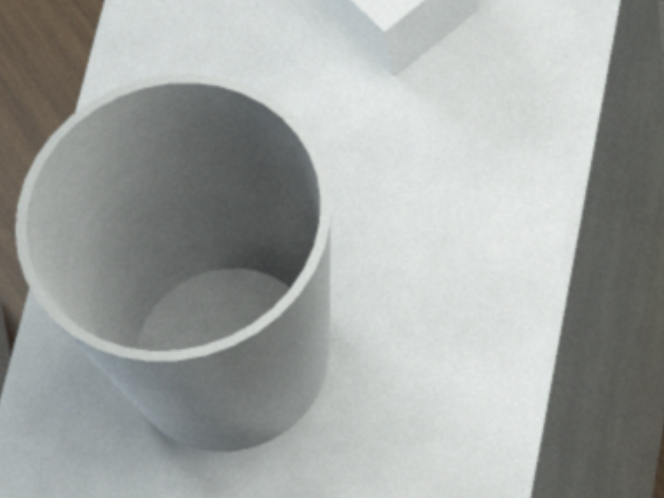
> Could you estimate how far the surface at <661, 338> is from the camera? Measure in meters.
1.315
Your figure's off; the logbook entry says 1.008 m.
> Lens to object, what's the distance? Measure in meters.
1.008
